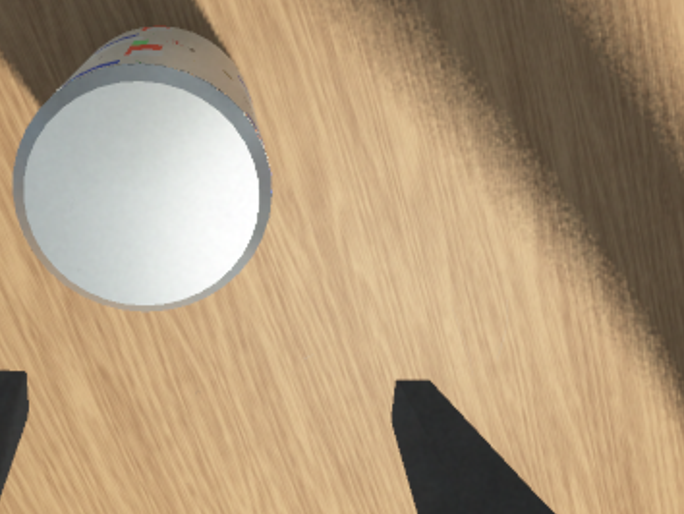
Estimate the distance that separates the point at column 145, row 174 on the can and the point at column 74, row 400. 18.5 centimeters
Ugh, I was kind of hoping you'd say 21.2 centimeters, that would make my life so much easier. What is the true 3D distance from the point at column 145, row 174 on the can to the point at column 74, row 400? 18.5 centimeters
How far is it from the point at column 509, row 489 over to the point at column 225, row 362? 26.2 centimeters
